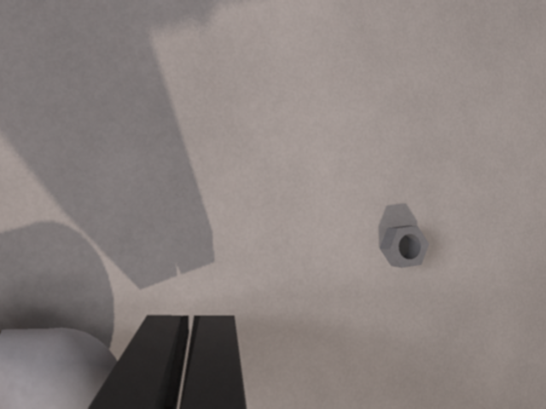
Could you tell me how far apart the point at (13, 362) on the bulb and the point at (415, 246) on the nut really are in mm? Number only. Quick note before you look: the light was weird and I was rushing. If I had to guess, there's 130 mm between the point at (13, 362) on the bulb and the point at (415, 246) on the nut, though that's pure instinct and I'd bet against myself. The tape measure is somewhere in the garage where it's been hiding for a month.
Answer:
95
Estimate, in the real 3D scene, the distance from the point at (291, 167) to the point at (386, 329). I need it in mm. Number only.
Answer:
47
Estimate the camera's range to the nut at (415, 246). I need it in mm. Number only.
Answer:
149
